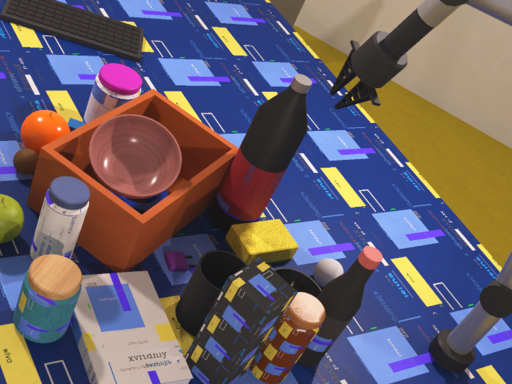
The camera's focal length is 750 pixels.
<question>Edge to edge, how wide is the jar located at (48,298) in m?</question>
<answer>0.073</answer>
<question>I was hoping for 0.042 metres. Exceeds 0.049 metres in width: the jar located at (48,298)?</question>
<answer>yes</answer>
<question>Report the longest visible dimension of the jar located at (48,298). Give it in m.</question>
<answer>0.122</answer>
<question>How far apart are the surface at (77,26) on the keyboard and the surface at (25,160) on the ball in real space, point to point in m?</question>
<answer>0.506</answer>
